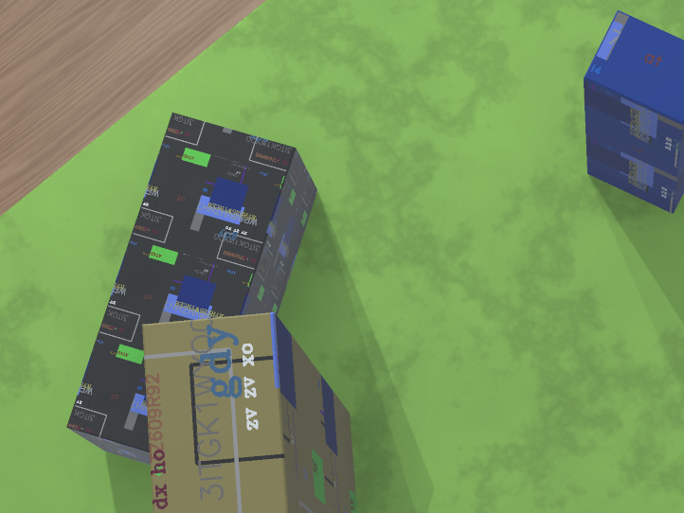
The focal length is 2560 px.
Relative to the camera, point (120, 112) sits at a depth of 2240 mm.
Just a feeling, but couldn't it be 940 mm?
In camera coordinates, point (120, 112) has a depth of 2240 mm.
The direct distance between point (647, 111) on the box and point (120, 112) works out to 1149 mm.
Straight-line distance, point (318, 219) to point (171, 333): 321 mm.
